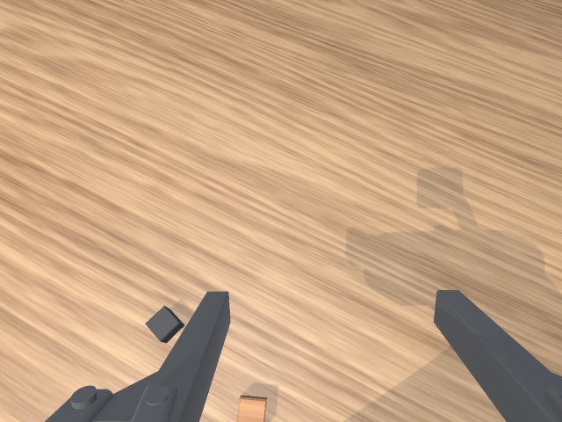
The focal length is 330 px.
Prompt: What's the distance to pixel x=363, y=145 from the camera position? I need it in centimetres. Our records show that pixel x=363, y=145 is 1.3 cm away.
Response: 1.3 cm can't be right. It looks like about 39 cm.

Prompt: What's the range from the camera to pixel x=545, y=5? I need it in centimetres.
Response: roughly 53 cm

